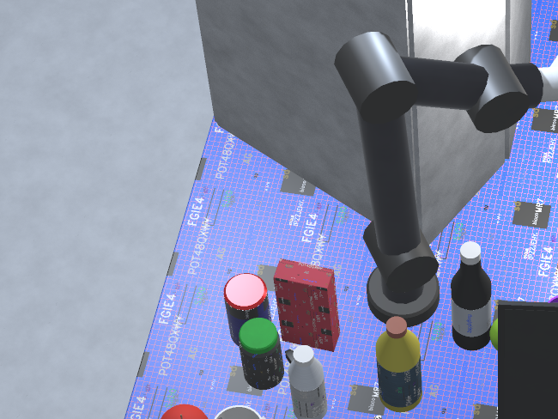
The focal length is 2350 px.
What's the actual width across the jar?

0.06 m

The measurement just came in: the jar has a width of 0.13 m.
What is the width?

0.13 m

